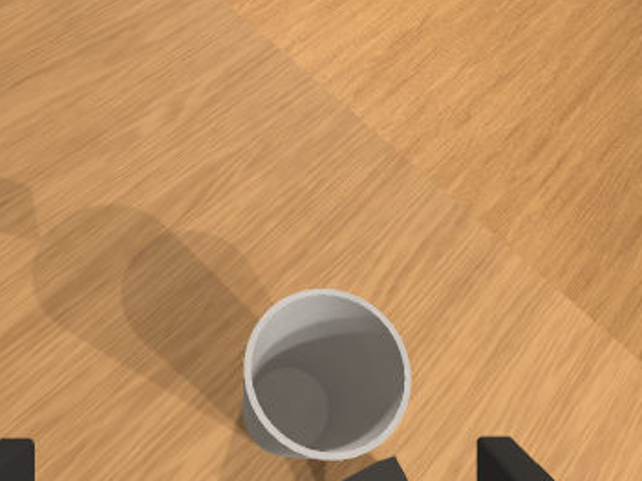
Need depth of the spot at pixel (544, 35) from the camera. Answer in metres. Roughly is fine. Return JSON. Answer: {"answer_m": 1.93}
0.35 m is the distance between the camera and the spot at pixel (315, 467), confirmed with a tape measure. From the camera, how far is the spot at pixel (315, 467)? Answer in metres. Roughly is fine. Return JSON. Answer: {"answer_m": 0.35}
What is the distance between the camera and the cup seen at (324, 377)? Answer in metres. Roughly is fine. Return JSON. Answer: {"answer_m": 0.36}
